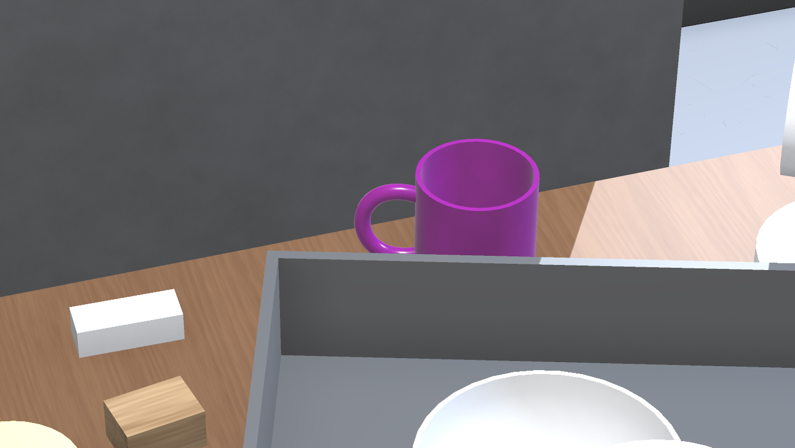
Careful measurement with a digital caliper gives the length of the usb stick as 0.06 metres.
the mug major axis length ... 0.1 metres.
